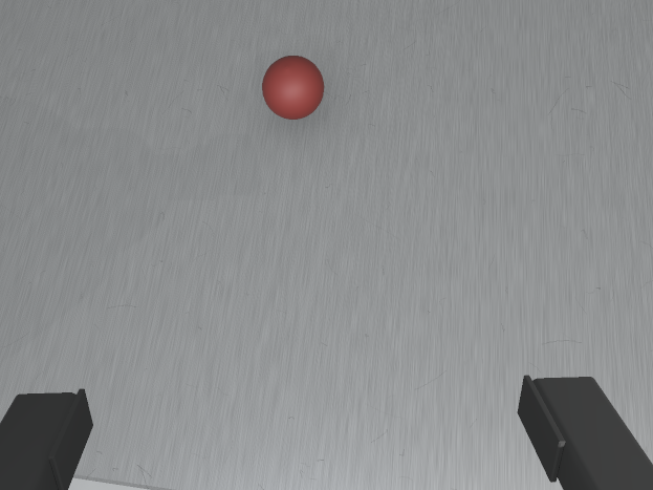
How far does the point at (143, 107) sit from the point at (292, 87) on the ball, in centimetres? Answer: 12.4 cm
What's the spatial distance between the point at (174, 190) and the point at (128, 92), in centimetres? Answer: 9.4 cm
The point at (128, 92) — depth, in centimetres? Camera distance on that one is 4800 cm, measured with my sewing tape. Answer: About 43.5 cm, going by the photo. Is 4800 cm a typo?
